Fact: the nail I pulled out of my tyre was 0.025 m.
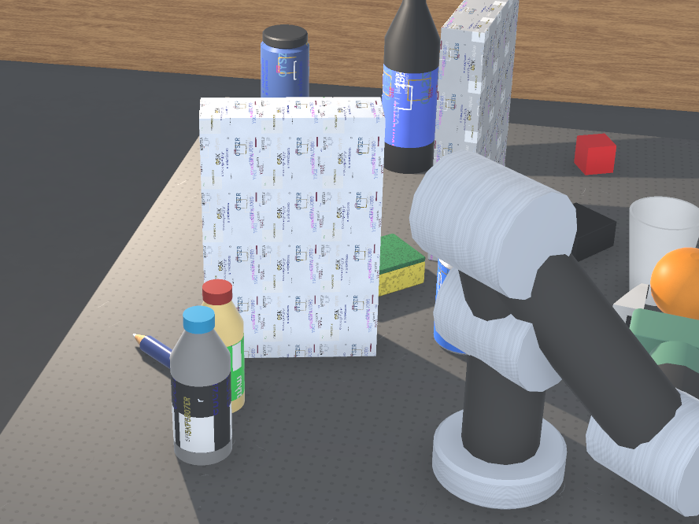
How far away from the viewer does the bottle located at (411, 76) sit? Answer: about 1.88 m
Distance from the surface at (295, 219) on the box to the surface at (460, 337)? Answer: about 0.26 m
